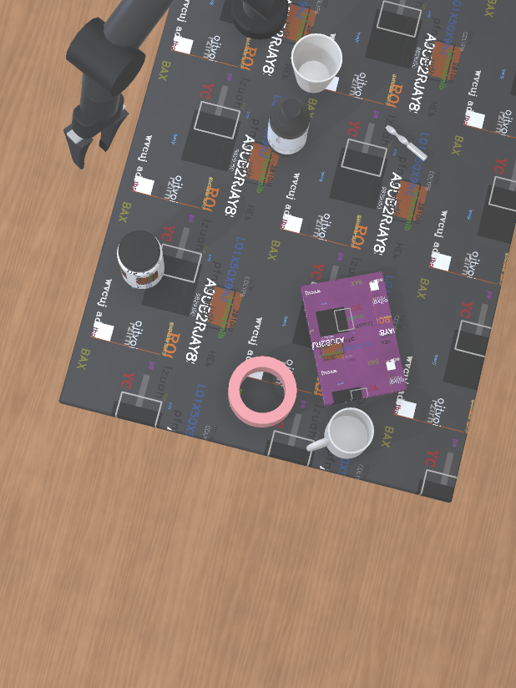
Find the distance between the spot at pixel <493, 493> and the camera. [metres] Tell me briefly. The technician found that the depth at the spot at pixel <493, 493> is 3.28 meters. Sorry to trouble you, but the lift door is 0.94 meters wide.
It's 3.28 meters away.
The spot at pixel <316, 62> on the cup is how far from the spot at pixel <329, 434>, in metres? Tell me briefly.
0.66 meters
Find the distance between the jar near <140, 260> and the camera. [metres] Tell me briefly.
It's 2.39 meters away.
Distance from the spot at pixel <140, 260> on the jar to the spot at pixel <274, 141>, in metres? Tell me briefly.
Straight line: 0.32 meters.
